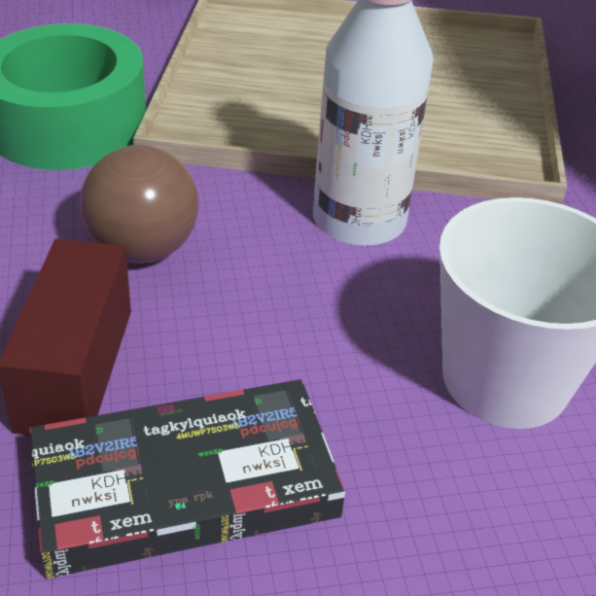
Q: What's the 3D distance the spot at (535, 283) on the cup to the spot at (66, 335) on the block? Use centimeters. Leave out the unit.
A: 23.5
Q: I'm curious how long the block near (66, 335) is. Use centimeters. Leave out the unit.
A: 9.6
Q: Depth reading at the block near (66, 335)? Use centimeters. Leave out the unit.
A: 43.2
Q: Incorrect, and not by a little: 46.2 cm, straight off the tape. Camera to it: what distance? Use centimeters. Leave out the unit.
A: 46.2
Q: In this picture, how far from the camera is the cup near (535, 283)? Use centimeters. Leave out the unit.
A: 51
